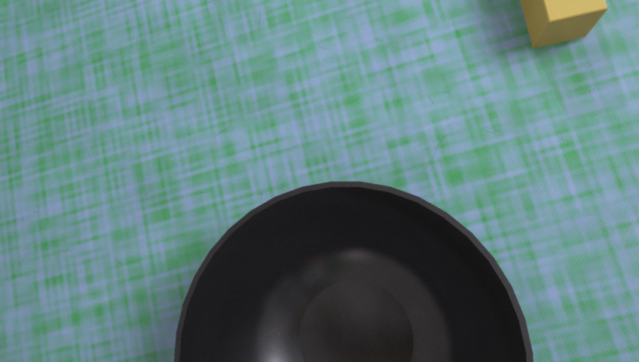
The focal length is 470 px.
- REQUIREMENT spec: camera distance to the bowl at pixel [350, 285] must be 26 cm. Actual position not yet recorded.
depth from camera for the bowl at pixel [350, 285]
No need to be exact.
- 30 cm
